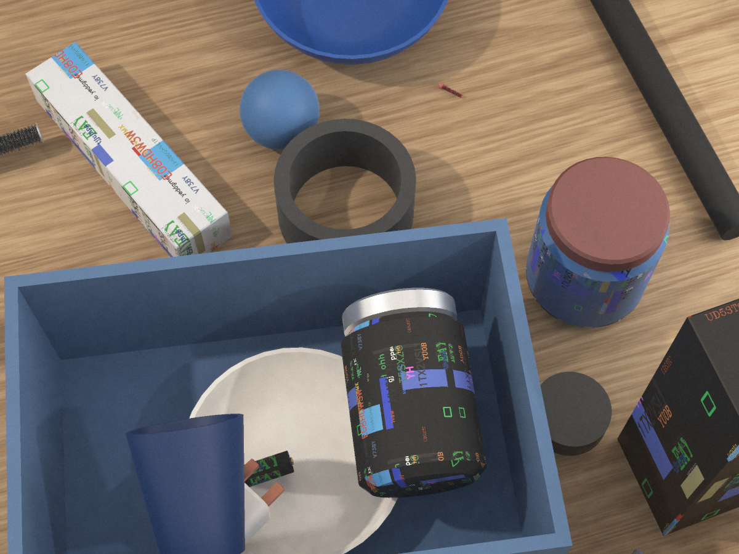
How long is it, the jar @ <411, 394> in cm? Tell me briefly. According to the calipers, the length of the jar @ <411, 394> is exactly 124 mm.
12.4 centimeters, going by the figure you gave.

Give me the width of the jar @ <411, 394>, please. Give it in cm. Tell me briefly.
7.4 centimeters

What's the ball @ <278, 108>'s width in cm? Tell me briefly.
5.5 centimeters

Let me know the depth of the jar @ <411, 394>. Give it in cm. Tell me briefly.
Depth: 73.1 centimeters.

